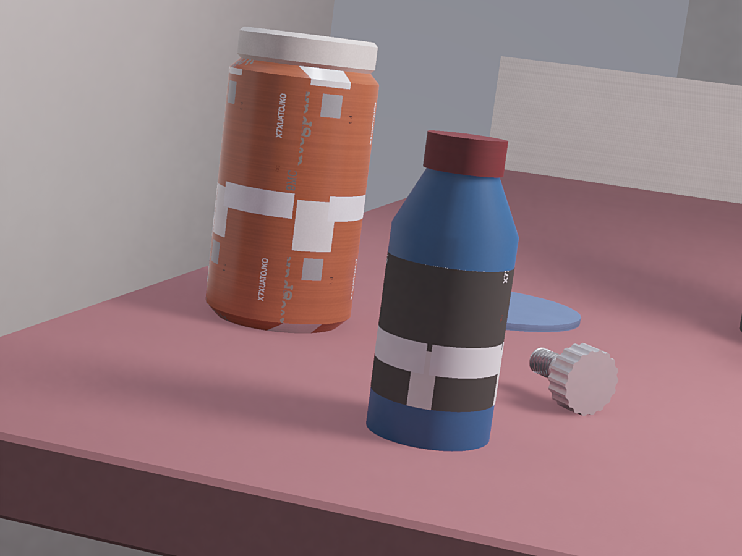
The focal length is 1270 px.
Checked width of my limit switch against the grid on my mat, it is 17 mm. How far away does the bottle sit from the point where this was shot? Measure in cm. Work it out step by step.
Actual span ≈ 4.7 cm
Opposite edges: (383, 282), (510, 300)
Span in pixels = √((510 − 383)² + (300 − 282)²) = 128 px
Depth = focal length × actual span ÷ span in pixels = 1270 × 4.7 ÷ 128 = 46.6 cm
